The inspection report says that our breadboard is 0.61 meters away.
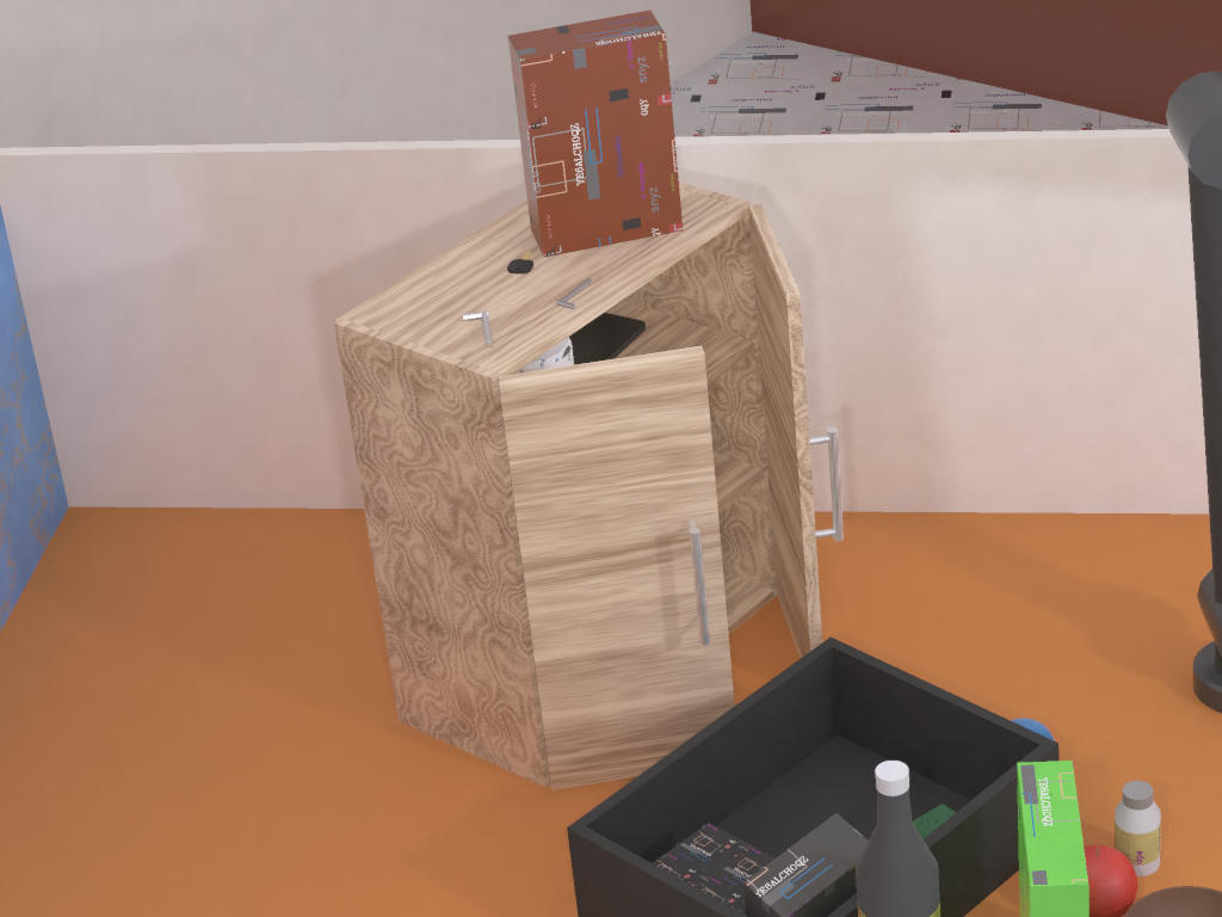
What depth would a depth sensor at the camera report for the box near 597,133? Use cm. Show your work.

True size ~ 15.9 cm
Edge pixels: (520, 142), (673, 124)
Apparent size = sqrt((673 - 520)**2 + (142 - 124)**2) = 154 px
Focal length ~ 2920 px
Distance from the camera = focal length * true size / apparent size = 2920 * 15.9 / 154 = 301.5 cm
